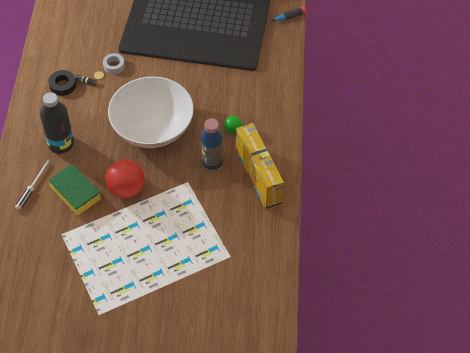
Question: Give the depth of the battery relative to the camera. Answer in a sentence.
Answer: The battery sits 228 centimeters from the camera.

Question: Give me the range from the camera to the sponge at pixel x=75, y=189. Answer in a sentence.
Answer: The depth of the sponge at pixel x=75, y=189 is 208 centimeters.

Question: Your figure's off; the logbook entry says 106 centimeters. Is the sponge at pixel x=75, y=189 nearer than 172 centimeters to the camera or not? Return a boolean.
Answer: true

